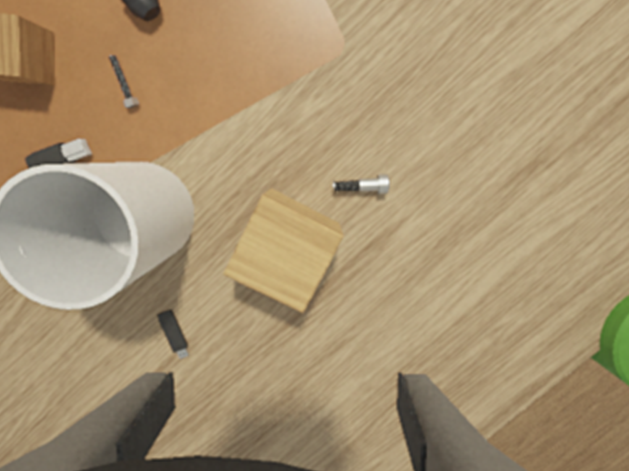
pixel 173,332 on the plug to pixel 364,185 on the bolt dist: 7.6 inches
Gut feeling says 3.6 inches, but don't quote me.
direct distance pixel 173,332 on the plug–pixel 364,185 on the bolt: 7.6 inches
